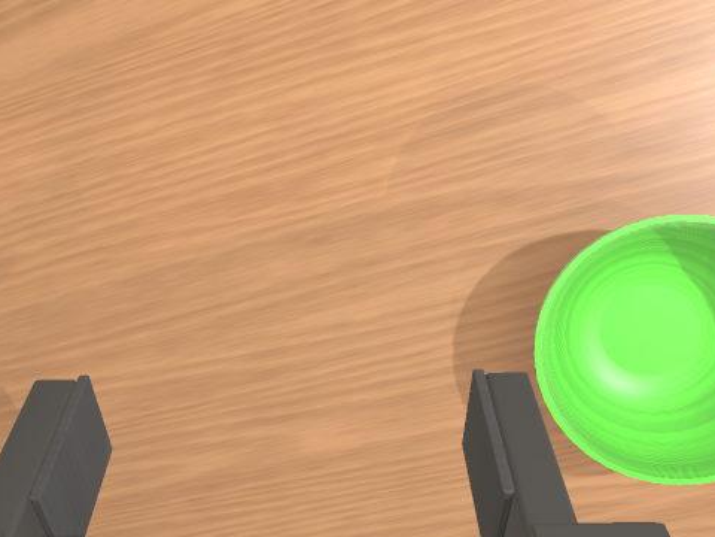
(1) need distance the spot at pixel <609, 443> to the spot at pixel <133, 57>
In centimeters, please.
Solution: The segment joining the spot at pixel <609, 443> and the spot at pixel <133, 57> has a length of 34.5 cm.
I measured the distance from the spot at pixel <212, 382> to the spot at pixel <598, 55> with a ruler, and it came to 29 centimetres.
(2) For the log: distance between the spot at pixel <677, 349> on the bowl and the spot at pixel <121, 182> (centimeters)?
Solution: Between the spot at pixel <677, 349> on the bowl and the spot at pixel <121, 182>, the distance is 33.4 cm.
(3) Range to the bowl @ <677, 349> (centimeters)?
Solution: Seen from the camera, the bowl @ <677, 349> lies at a depth of 37.3 cm.
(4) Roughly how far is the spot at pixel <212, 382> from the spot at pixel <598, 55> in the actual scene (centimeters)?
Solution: The straight-line distance between the spot at pixel <212, 382> and the spot at pixel <598, 55> is 29 cm.
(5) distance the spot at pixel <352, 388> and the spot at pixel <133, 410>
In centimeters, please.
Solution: In the real scene, the spot at pixel <352, 388> and the spot at pixel <133, 410> are separated by 14.4 cm, point to point.
